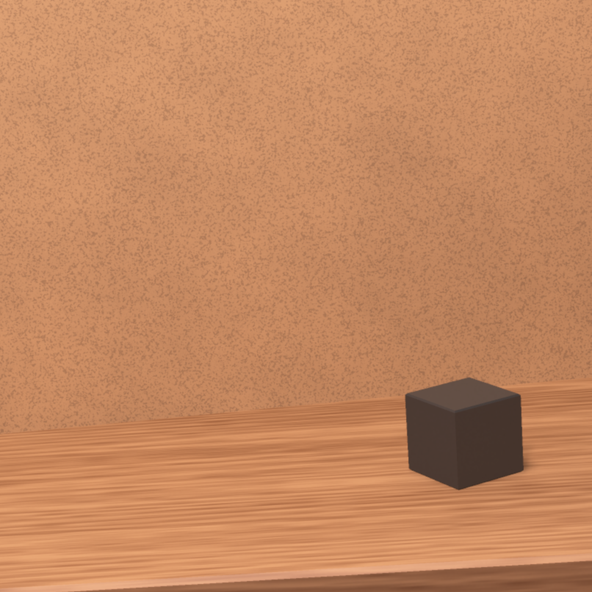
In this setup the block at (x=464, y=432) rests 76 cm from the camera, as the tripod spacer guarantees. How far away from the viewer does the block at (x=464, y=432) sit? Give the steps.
Distance from the camera ≈ 76.0 cm (from the question)
So the depth is 76.0 cm.
